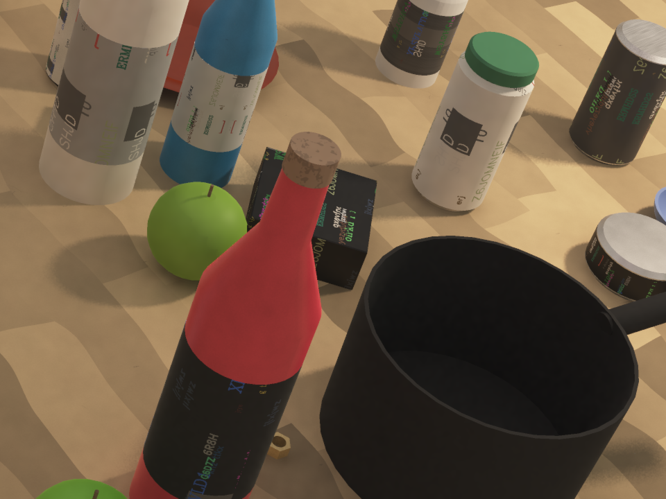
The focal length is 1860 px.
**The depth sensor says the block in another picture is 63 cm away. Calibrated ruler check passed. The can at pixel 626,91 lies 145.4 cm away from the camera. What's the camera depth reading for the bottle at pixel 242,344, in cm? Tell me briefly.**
96.3 cm.

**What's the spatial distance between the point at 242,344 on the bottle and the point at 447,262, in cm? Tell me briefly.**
It comes to 26.8 cm.

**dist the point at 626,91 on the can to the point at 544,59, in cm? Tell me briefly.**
I get 15.9 cm.

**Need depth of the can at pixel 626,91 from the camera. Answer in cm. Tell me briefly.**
The answer is 145.4 cm.

